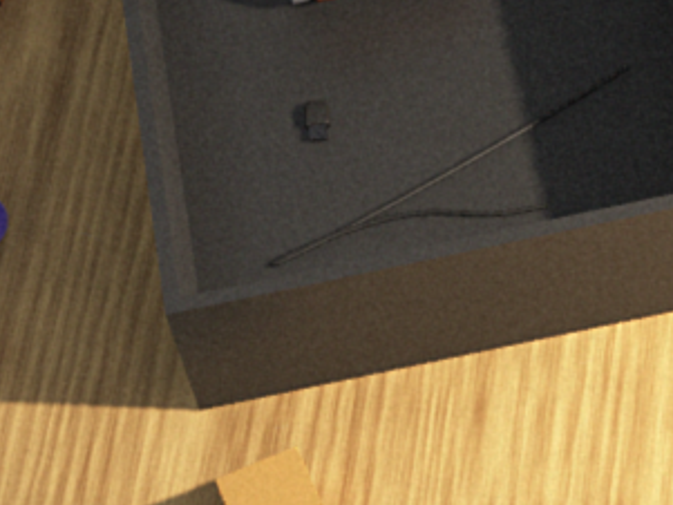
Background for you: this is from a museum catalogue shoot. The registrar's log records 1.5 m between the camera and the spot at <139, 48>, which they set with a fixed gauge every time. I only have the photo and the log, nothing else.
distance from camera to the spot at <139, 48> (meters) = 1.5
